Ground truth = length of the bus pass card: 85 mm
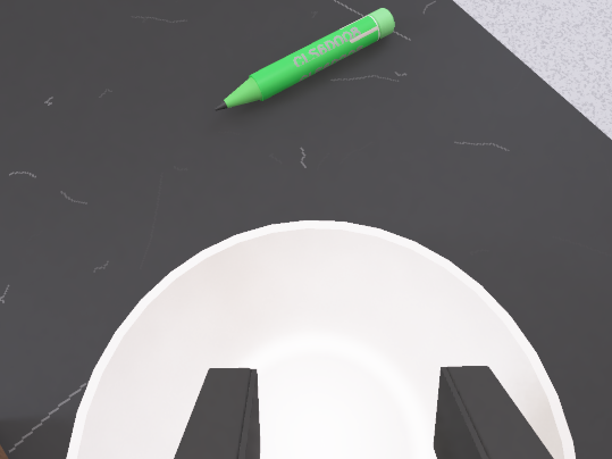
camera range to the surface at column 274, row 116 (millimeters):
219
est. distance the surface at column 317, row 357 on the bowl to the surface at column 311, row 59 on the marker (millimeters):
129
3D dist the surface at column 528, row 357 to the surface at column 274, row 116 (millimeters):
140
